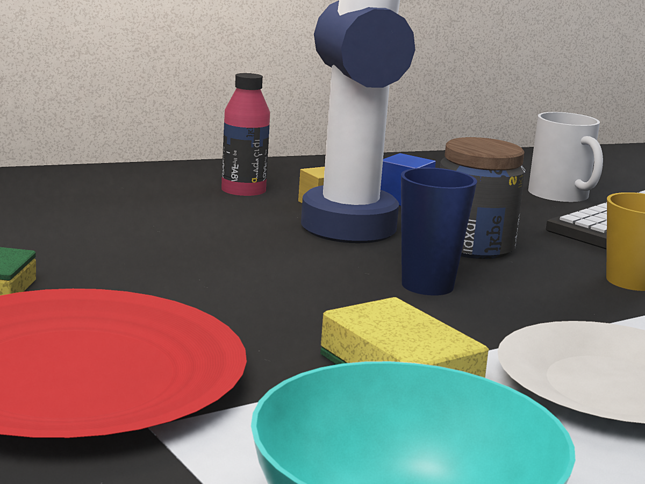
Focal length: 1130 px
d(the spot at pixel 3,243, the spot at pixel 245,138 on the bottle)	30.4 centimeters
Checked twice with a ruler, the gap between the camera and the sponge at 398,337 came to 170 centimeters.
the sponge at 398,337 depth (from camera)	170 centimeters
